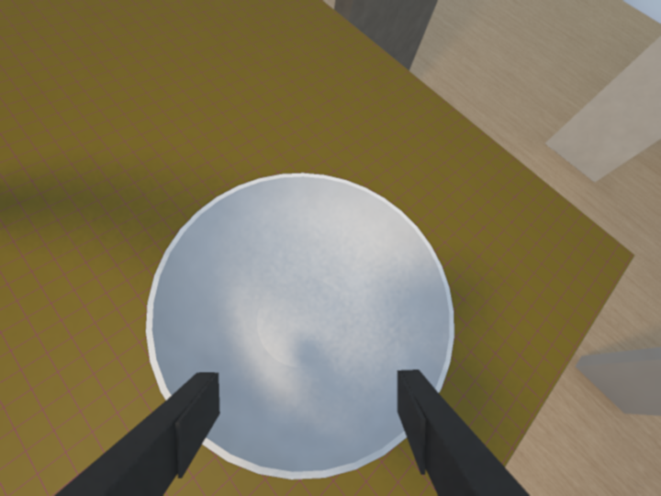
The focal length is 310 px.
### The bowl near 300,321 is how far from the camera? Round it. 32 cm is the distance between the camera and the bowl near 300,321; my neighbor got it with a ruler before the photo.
32 cm from the camera.

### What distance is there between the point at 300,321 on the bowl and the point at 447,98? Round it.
258 cm

